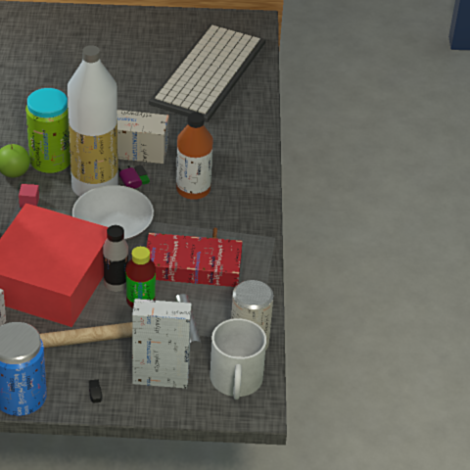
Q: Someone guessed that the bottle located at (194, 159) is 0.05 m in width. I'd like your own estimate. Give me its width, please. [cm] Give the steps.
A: Distance ≈ 258.0 cm
Edges: (178, 155), (212, 156)
Span in the image = √((212 - 178)² + (156 - 155)²) = 34 px
Focal length ≈ 1410 px
Physical span = distance × span in the image / focal length = 258.0 × 34 / 1410 = 6.2 cm
